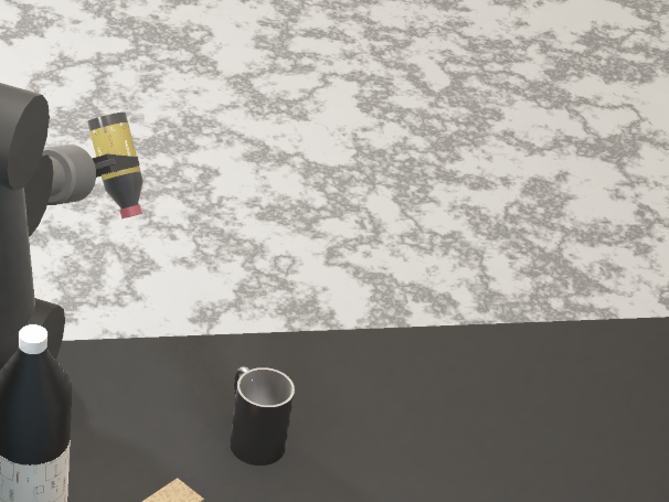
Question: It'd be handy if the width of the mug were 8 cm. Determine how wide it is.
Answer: ~7 cm.

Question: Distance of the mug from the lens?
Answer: ~212 cm.

